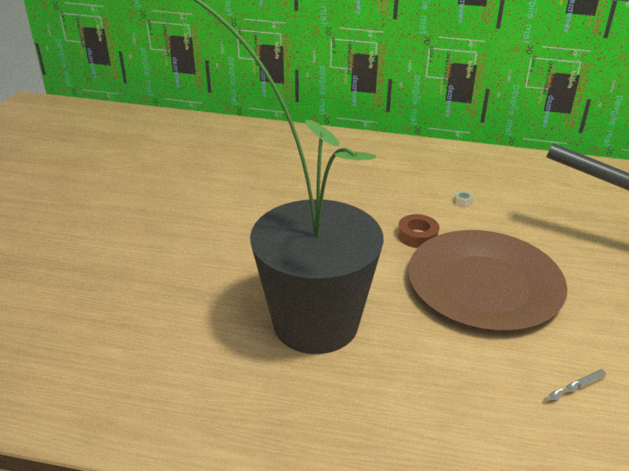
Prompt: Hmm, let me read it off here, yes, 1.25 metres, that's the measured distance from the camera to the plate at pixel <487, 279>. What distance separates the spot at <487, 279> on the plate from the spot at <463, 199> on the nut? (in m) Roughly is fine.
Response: 0.25 metres

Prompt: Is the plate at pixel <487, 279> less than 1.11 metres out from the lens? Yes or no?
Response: no

